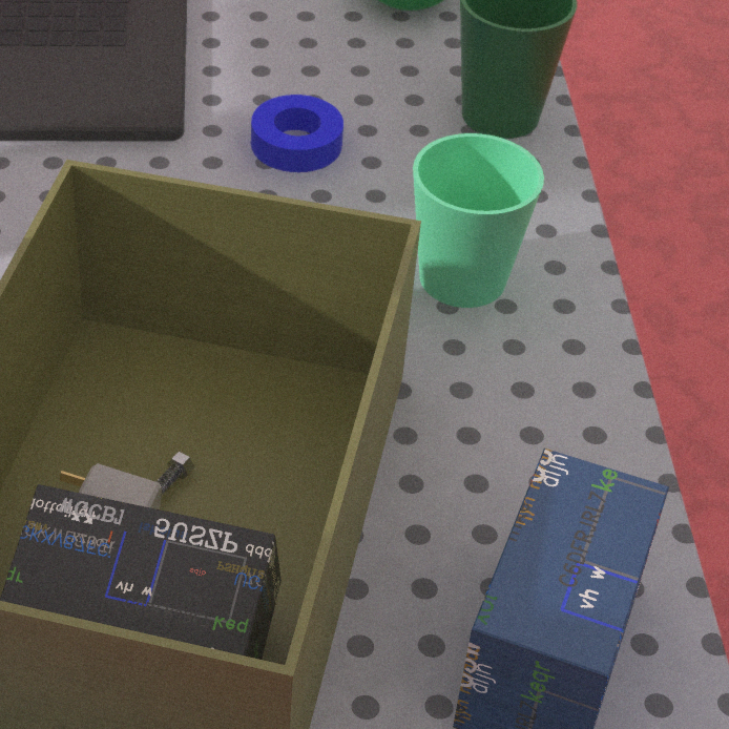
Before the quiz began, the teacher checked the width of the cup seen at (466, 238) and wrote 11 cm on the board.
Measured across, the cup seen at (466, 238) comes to 11 cm.
